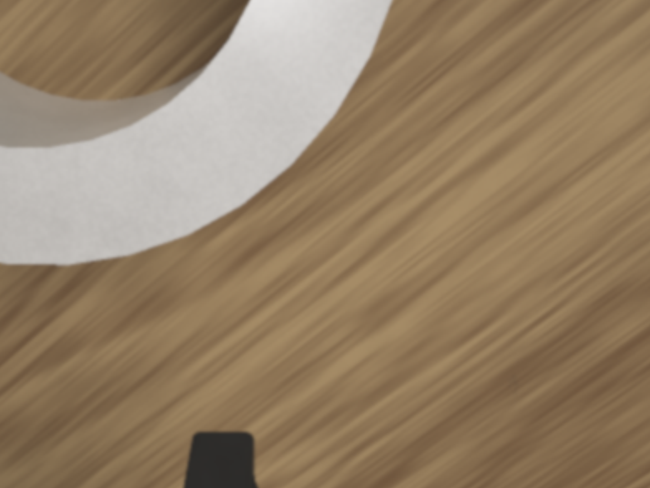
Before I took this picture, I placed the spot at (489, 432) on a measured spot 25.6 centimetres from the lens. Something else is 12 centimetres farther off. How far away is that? That comes to 37.6 centimetres.
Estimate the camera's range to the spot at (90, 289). 23.8 centimetres.
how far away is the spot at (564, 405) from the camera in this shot The camera is 25.4 centimetres from the spot at (564, 405).
